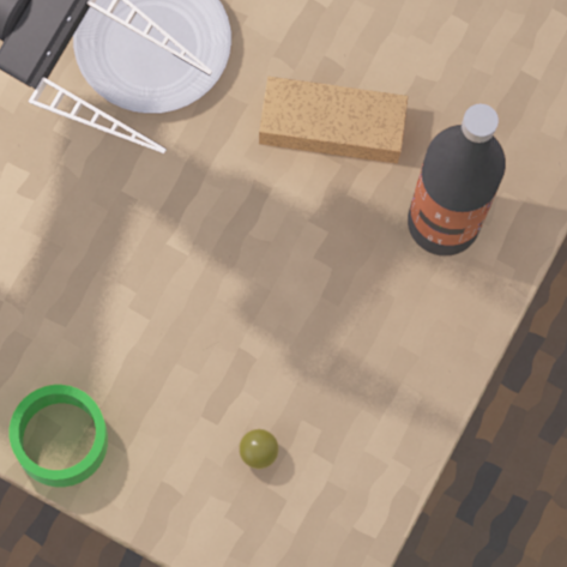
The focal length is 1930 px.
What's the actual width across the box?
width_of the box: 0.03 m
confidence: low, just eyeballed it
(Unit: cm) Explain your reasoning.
Distance from the camera ≈ 198.8 cm
Opposite edges: (328, 152), (337, 87)
Span in pixels = √((337 - 328)² + (152 - 87)²) = 66 px
Actual span = distance from the camera × span in pixels / focal length = 198.8 × 66 / 1930 = 6.8 cm
